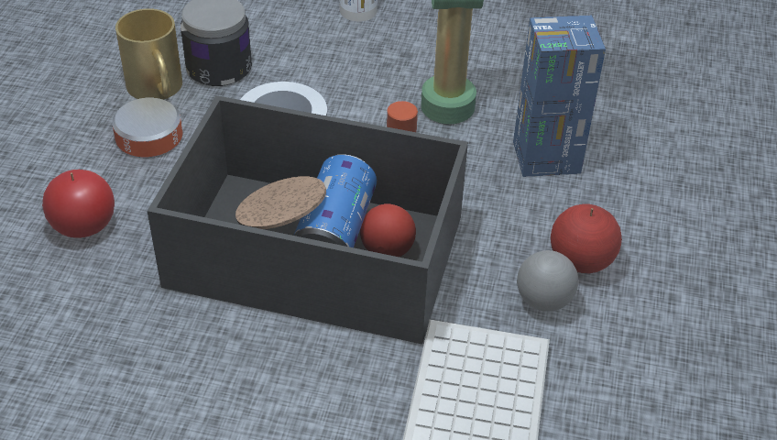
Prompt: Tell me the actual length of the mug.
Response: 0.12 m

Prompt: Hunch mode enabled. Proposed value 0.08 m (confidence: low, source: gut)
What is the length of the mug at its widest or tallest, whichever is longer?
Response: 0.12 m

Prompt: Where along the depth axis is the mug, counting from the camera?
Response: 1.41 m

